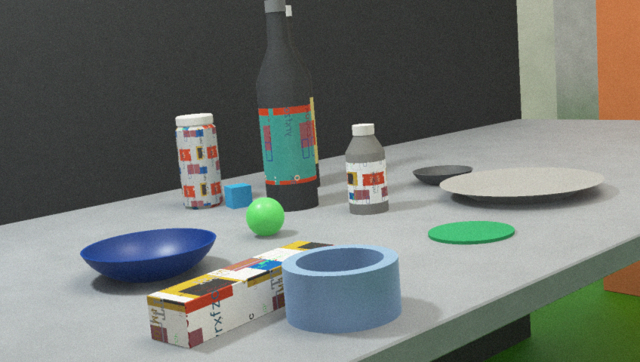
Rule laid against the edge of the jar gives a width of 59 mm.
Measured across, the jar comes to 59 mm.
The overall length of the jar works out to 144 mm.
